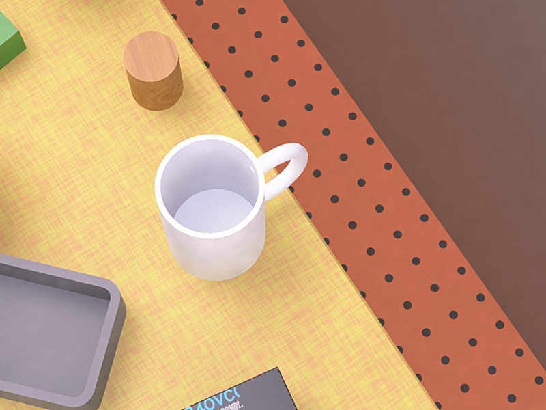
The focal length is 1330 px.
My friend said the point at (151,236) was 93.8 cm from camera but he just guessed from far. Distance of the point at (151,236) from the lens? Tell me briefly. Looks like 88.1 cm.
